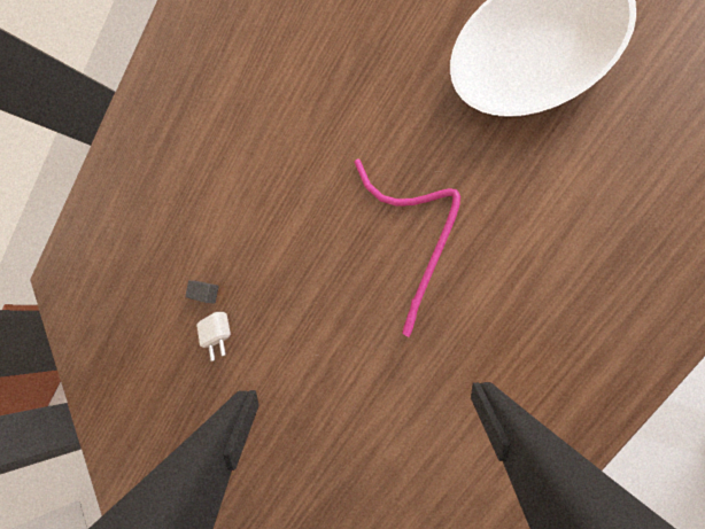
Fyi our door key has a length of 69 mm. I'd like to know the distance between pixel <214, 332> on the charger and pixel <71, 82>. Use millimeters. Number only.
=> 2639
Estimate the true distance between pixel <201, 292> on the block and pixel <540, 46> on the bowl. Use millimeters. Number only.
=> 415
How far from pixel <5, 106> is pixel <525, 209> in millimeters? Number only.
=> 2890
